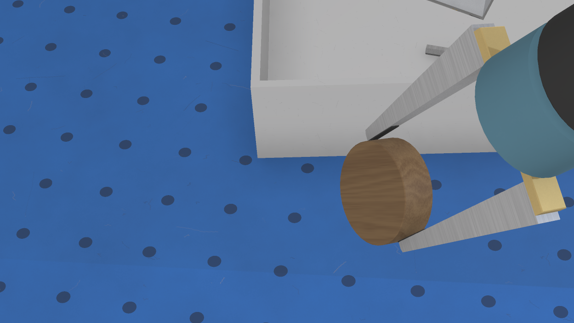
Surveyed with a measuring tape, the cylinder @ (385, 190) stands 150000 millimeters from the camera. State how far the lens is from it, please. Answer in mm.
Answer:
I think there's been a mix-up: it looks like 650 millimeters, not 150000 millimeters.
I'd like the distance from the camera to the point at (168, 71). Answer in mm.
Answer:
Its depth is about 910 millimeters.
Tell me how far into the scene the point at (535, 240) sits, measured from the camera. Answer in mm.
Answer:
Its depth is about 782 millimeters.
